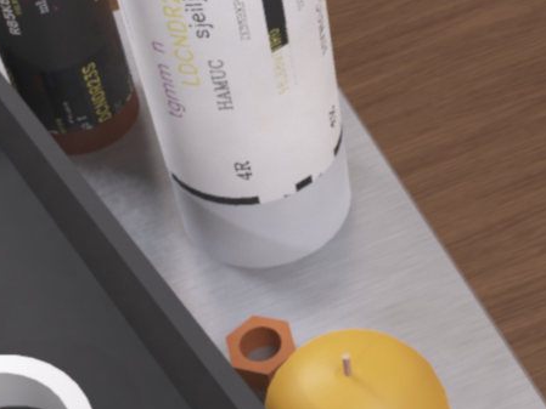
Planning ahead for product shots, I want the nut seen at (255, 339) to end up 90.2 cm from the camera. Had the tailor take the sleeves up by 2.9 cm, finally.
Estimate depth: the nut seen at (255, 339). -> Its depth is about 48.1 cm.
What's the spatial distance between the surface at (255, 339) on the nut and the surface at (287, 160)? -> Around 7.3 cm, point to point.
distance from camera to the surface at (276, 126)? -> 45.7 cm.
